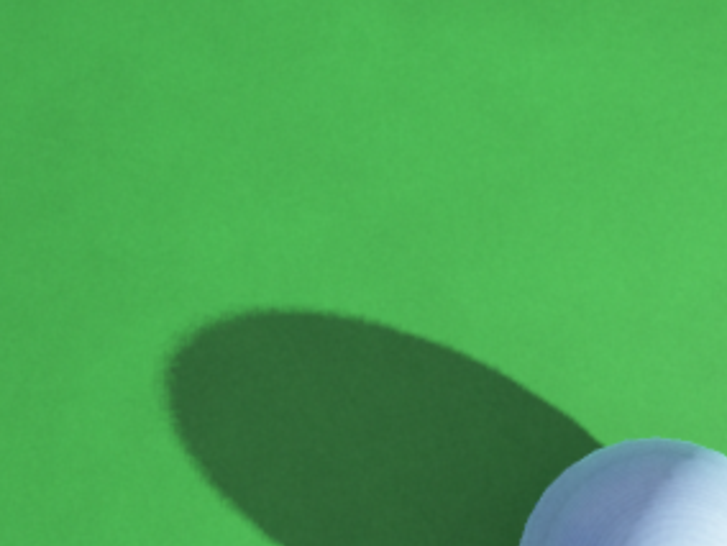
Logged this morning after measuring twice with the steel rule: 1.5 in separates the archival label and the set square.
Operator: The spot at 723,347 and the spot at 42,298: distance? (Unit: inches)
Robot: 5.8 in
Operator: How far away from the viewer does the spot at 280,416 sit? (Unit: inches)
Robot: 8.7 in
